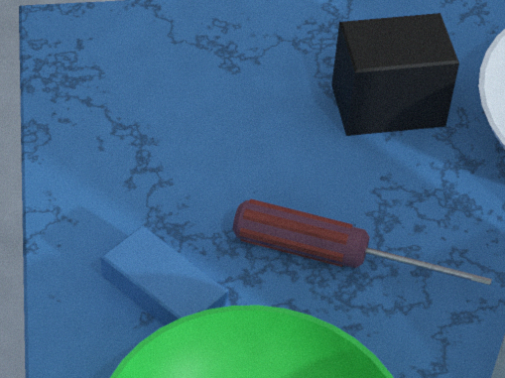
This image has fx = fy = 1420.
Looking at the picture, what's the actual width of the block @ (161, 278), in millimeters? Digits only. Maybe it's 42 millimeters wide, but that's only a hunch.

34

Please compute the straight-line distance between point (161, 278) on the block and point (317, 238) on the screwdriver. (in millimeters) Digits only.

86

